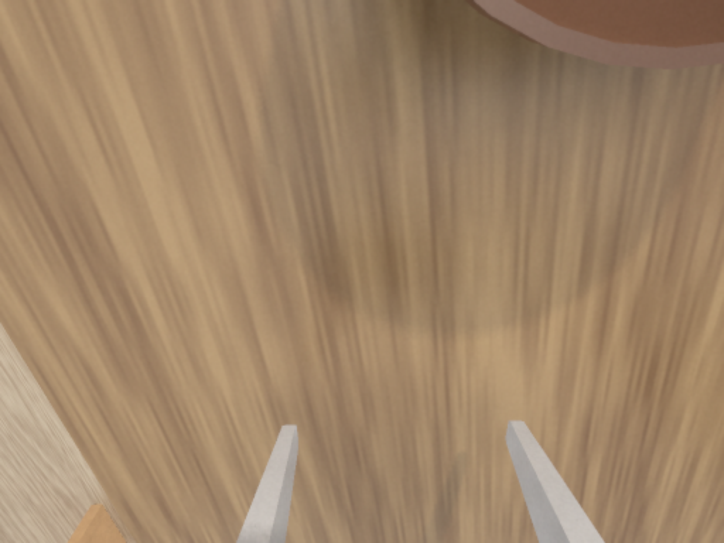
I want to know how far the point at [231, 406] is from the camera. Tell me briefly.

In camera coordinates, the point at [231, 406] has a depth of 6.2 inches.

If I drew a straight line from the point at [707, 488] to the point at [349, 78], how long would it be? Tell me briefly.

From the point at [707, 488] to the point at [349, 78] it is 8.7 inches.

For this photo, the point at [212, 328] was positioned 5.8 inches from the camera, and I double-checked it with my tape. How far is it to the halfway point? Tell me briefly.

Going by the figure you gave, it's 2.9 inches.

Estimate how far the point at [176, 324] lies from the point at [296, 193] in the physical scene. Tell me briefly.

Going straight from the point at [296, 193] to the point at [176, 324] covers 2.7 inches.

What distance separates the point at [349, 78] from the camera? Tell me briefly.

The camera is separated from the point at [349, 78] by 4.4 inches.

